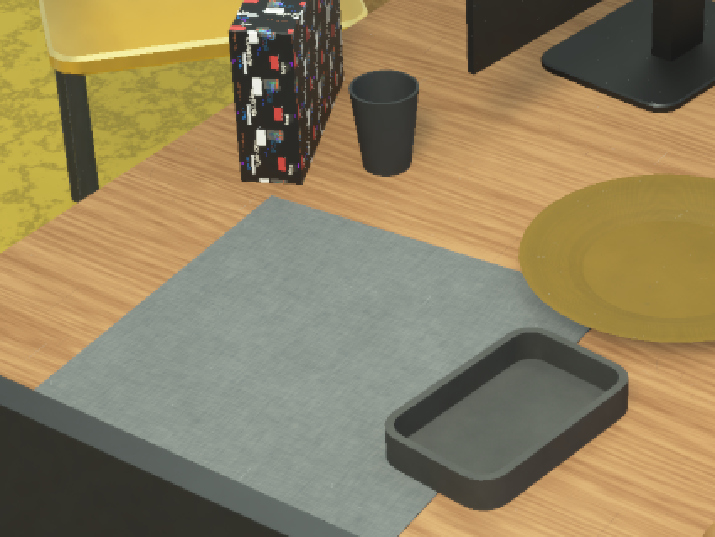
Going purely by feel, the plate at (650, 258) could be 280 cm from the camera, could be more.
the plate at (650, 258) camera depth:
206 cm.
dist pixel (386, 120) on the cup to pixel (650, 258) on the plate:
28 cm.
